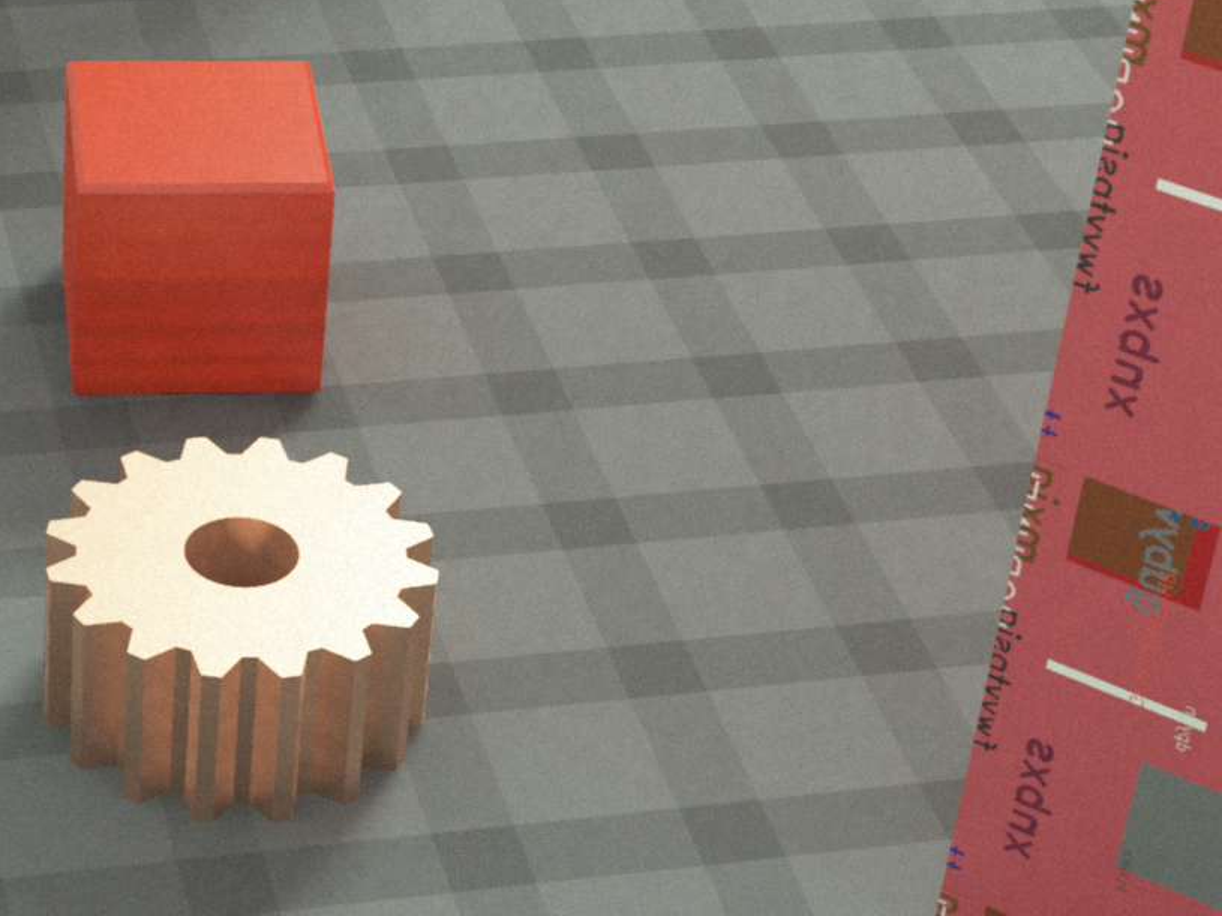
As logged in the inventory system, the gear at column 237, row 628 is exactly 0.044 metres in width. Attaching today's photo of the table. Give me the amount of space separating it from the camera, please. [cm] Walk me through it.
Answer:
Actual size = 4.4 cm (from the question)
Edge pixels: (46, 626), (431, 634)
Apparent size = √((431 − 46)² + (634 − 626)²) = 385 px
Focal length ≈ 3520 px
Depth = focal length × actual size ÷ apparent size = 3520 × 4.4 ÷ 385 = 40.2 cm
